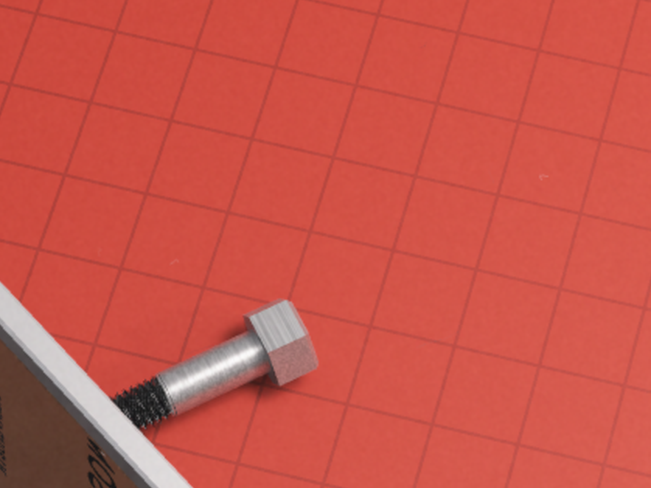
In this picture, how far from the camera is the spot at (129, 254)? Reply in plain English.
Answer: The distance between the lens and the spot at (129, 254) is 111.7 cm.
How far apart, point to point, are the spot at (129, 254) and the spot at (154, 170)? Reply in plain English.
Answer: The Euclidean distance from the spot at (129, 254) to the spot at (154, 170) measures 3.3 cm.
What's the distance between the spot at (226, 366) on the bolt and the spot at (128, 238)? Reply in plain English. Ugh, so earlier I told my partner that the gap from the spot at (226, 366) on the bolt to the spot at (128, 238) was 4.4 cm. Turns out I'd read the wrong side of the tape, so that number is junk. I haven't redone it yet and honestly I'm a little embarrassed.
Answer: Going straight from the spot at (226, 366) on the bolt to the spot at (128, 238) covers 7 cm.
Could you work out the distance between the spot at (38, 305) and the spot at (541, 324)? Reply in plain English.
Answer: Taking depth into account, the spot at (38, 305) and the spot at (541, 324) are 17 cm apart.
